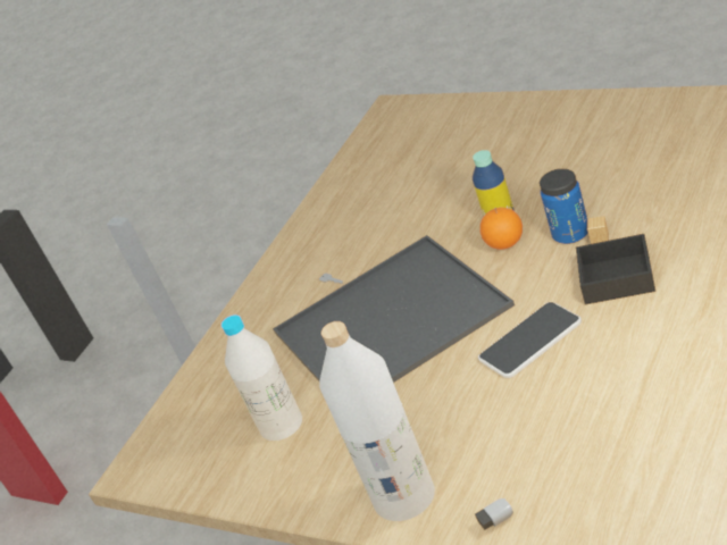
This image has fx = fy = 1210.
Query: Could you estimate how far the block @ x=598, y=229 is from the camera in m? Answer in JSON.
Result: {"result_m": 1.93}
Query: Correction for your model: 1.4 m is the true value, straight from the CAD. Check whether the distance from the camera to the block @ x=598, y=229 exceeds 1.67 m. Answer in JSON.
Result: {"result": false}
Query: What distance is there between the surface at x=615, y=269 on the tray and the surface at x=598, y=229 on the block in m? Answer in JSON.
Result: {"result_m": 0.06}
